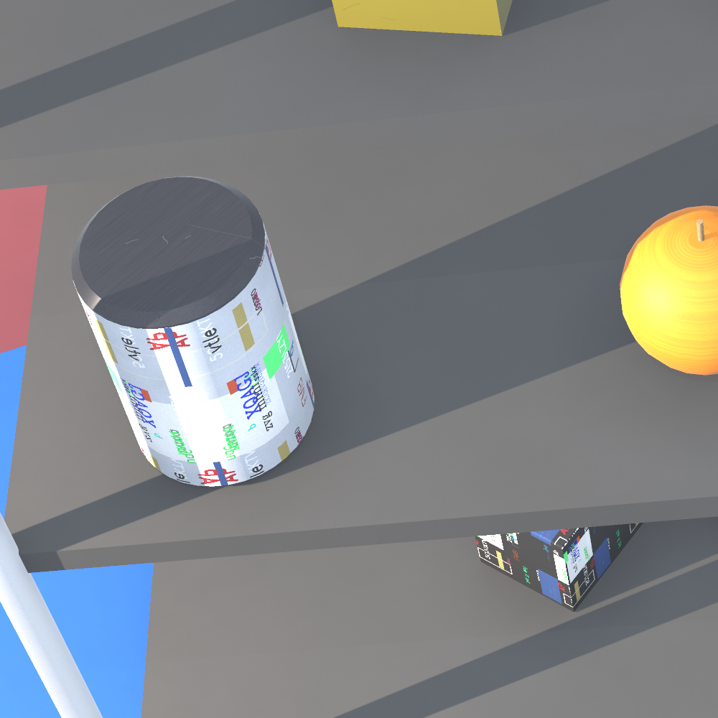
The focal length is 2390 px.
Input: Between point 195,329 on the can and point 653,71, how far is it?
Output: approx. 21.3 centimeters
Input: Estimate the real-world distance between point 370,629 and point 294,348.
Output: approx. 27.1 centimeters
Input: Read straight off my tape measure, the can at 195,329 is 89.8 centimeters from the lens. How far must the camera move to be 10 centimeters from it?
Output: 79.8 centimeters
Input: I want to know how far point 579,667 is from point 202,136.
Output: approx. 47 centimeters
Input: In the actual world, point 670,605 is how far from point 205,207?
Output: approx. 37.8 centimeters
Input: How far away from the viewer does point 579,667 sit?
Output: approx. 116.4 centimeters
